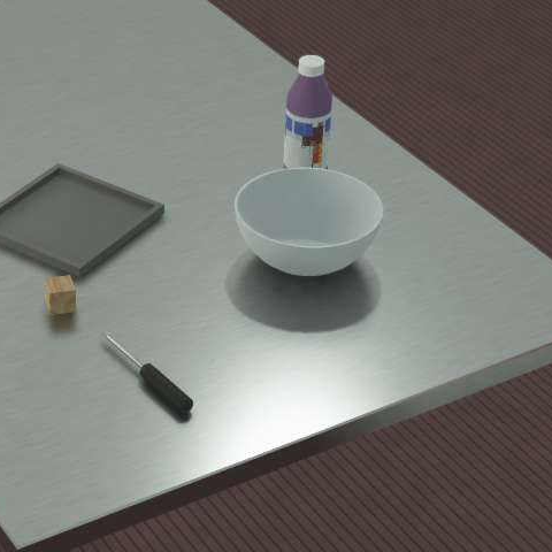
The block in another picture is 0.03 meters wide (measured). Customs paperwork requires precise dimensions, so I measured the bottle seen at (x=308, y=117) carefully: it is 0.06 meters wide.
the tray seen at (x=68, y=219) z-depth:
2.37 meters
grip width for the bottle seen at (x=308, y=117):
0.06 meters
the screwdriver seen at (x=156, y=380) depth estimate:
2.05 meters
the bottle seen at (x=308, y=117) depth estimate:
2.38 meters
